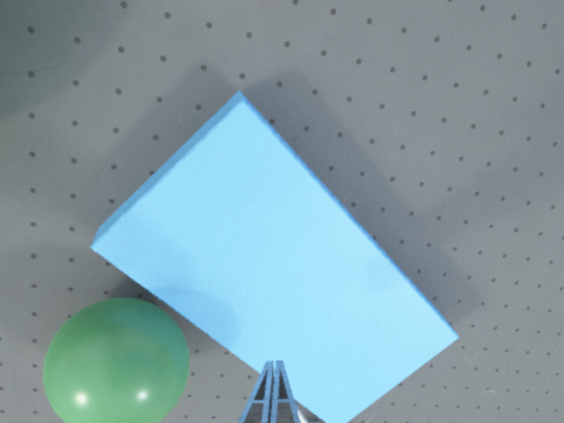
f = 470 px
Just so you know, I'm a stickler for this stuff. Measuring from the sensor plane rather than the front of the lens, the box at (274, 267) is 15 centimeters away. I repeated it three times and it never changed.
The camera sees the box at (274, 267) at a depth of 15 centimeters.
